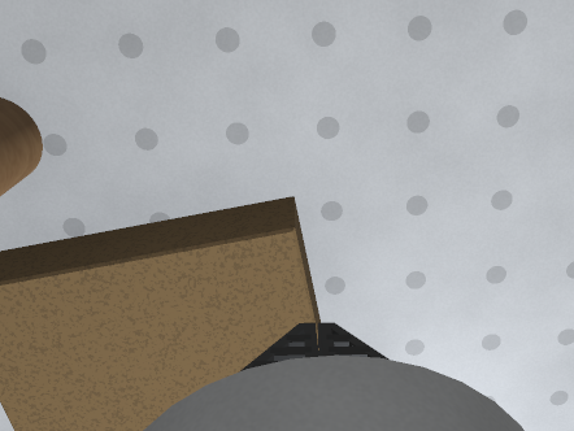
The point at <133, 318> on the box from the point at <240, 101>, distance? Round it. 7 centimeters
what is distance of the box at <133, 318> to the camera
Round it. 16 centimeters
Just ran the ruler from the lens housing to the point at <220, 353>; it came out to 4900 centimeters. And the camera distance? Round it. About 16 centimeters, going by the photo. Is 4900 centimeters a typo?
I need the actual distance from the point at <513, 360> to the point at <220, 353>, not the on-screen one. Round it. 10 centimeters
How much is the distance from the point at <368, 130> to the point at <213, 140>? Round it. 4 centimeters
